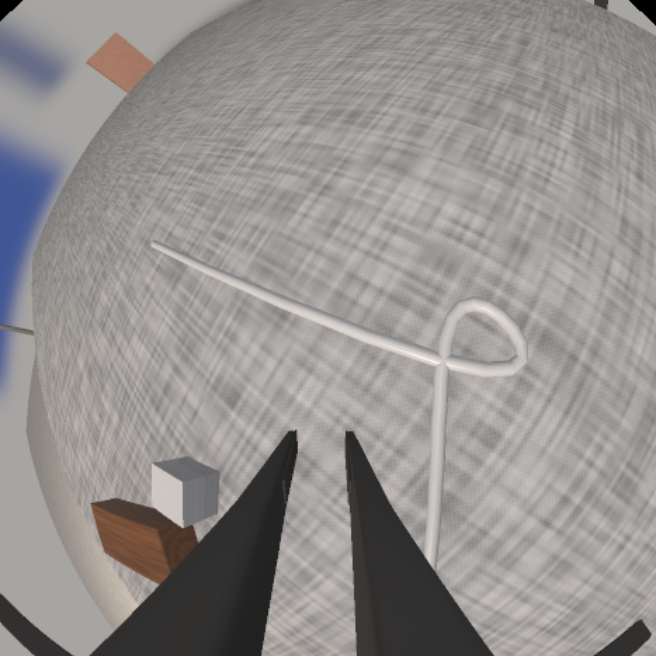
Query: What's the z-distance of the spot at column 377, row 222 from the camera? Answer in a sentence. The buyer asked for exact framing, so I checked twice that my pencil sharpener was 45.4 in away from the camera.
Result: The distance from the camera to the spot at column 377, row 222 is 5 in.
